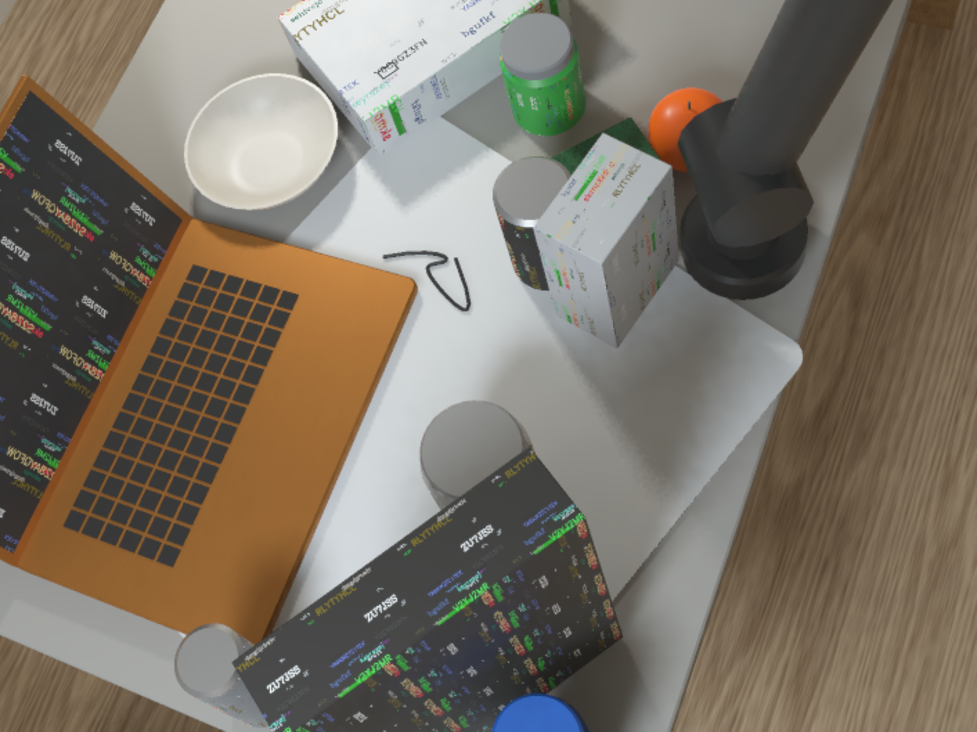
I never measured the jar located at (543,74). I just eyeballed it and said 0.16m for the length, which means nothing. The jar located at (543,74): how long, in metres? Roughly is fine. 0.11m
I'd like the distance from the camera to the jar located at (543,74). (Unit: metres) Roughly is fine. 1.17m
